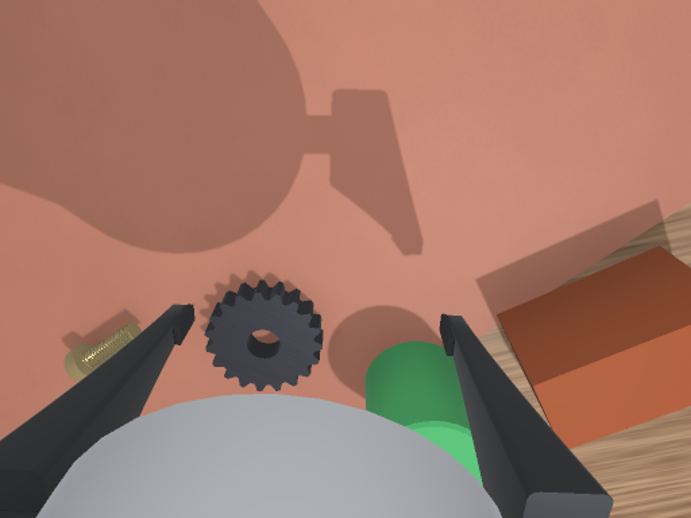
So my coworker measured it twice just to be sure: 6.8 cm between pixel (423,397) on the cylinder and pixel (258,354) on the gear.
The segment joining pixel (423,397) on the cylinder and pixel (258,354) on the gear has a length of 6.8 cm.
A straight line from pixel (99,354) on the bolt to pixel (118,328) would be 1.3 cm long.
